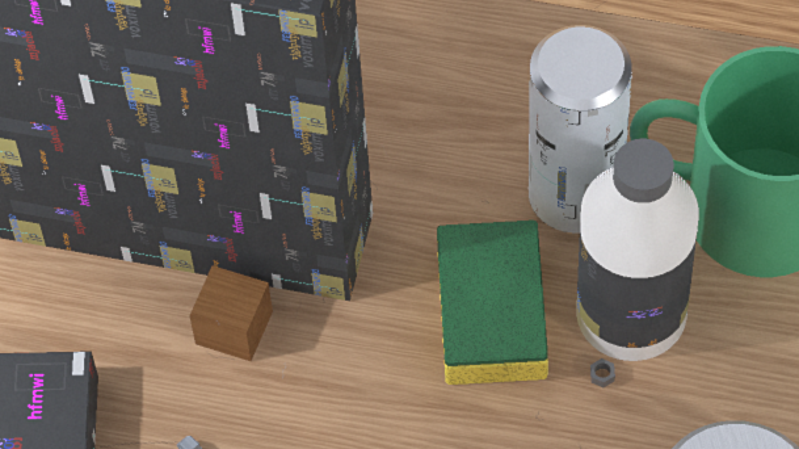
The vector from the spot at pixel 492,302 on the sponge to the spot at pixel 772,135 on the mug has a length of 0.19 metres.
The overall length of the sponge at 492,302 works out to 0.09 metres.
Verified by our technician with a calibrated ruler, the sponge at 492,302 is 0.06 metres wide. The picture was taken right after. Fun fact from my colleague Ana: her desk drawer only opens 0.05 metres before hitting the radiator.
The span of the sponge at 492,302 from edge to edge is 0.06 metres.
